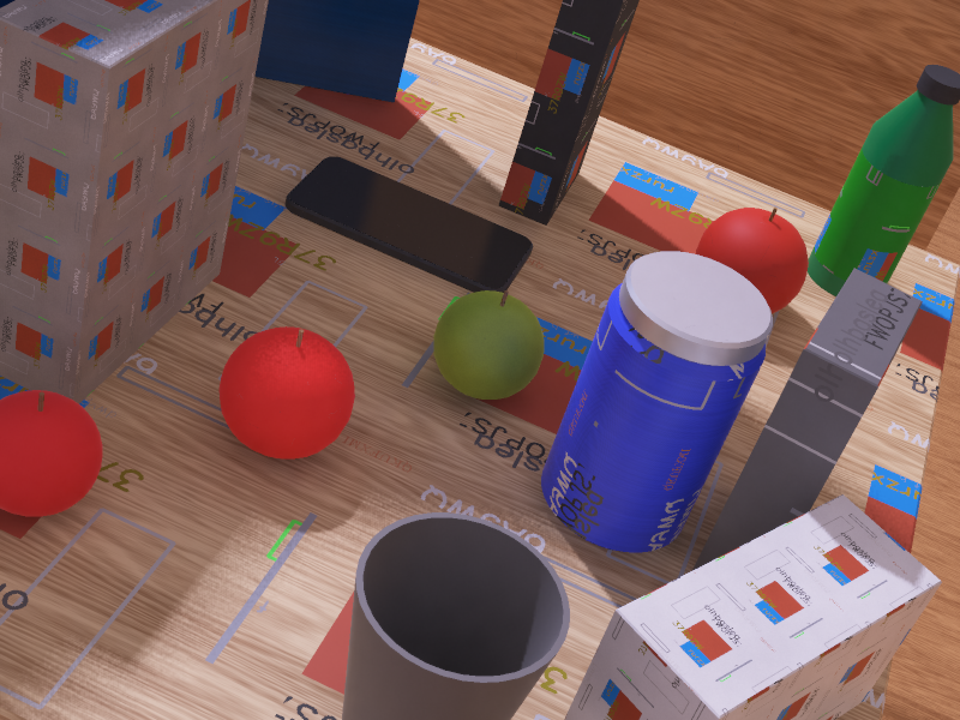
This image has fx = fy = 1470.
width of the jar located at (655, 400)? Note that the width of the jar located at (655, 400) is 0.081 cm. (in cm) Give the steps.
0.081 cm can't be right, so I'll go by the picture.
Depth ~ 75.5 cm
Endpoints: (583, 368), (726, 436)
Apparent size = sqrt((726 - 583)**2 + (436 - 368)**2) = 158 px
True size = depth * apparent size / focal length = 75.5 * 158 / 1470 = 8.1 cm
